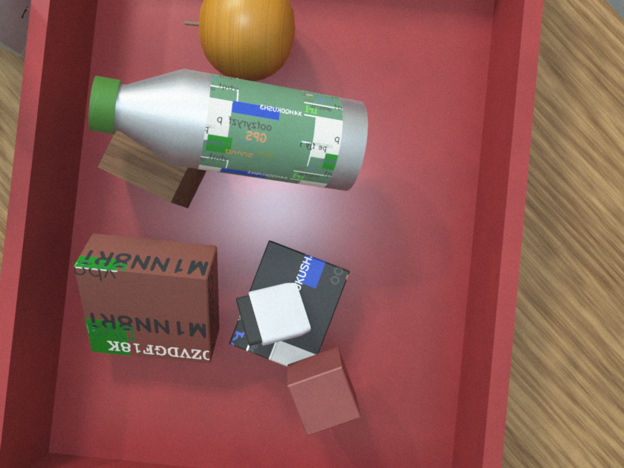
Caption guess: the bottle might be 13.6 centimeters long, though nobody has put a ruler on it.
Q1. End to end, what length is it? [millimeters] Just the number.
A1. 151

